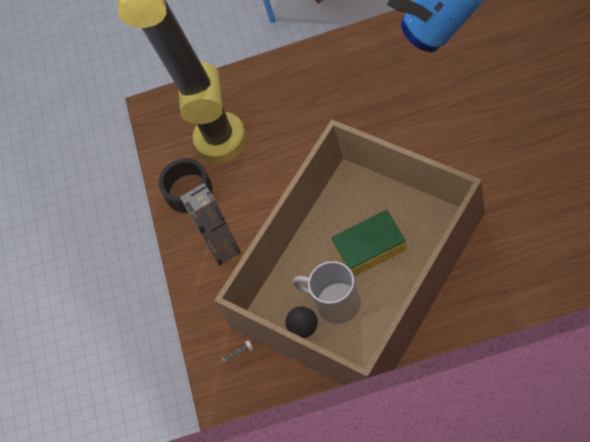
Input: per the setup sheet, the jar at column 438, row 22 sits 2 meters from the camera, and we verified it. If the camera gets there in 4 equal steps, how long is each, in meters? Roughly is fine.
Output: 0.5 meters
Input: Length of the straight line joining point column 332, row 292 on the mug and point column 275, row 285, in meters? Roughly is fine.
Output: around 0.1 meters
